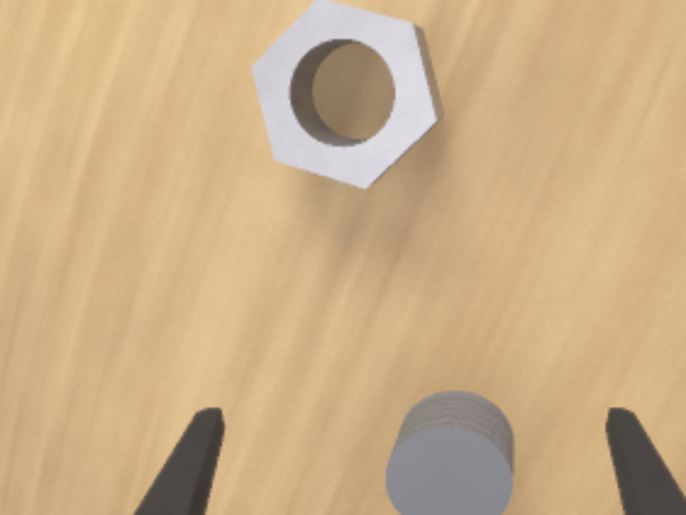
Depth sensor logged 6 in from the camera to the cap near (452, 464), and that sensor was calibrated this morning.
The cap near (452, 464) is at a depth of 6 in.
